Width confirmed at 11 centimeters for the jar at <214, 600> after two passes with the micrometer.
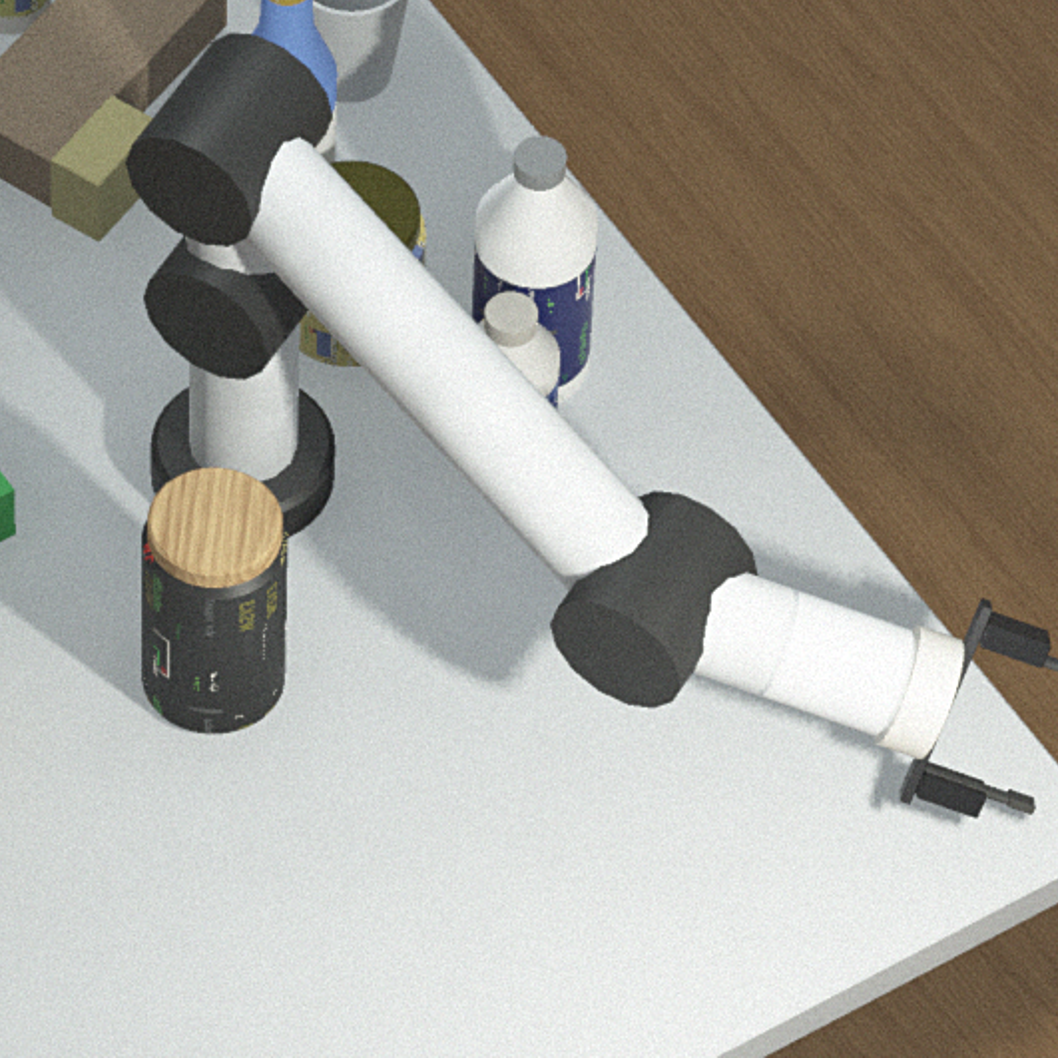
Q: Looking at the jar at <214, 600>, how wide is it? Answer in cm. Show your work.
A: Physical size = 11.0 cm (from the question)
Answer: 11.0 cm
